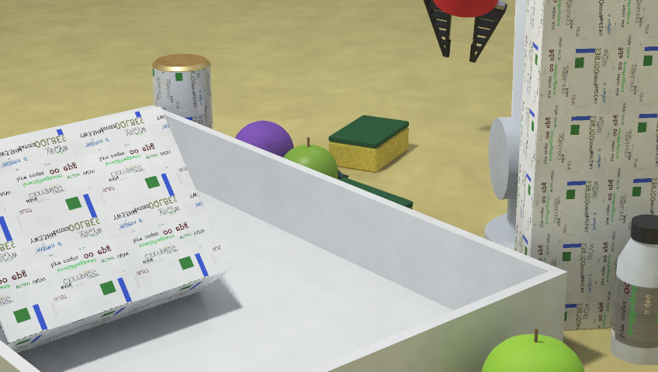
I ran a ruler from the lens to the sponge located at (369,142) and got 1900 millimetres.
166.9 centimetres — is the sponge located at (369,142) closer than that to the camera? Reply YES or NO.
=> NO
